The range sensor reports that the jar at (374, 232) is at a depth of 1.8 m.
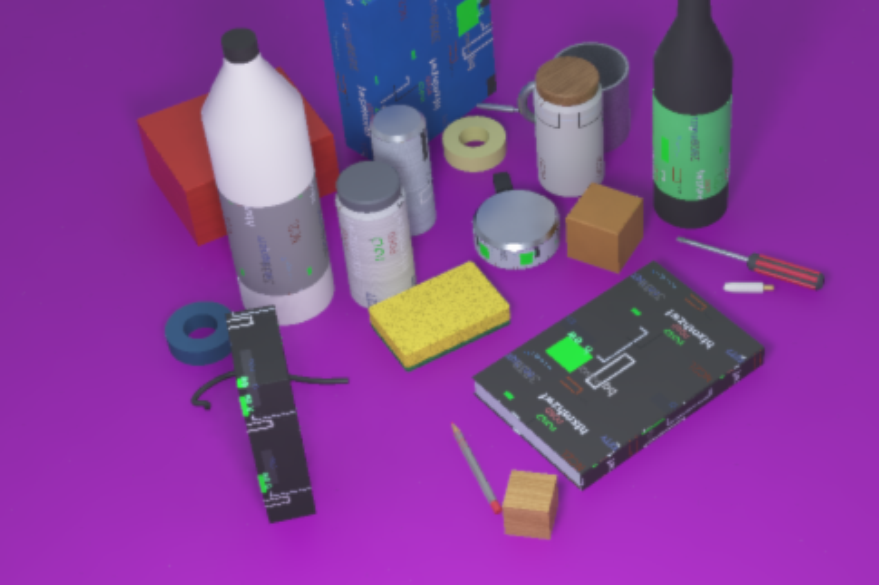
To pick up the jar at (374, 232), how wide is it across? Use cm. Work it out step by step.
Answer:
Distance from the camera ≈ 180.0 cm (as stated)
Opposite edges: (343, 237), (408, 227)
Size in pixels = sqrt((408 - 343)^2 + (237 - 227)^2) = 66 px
Focal length ≈ 1940 px
Real size = distance from the camera * size in pixels / focal length = 180.0 * 66 / 1940 = 6.1 cm
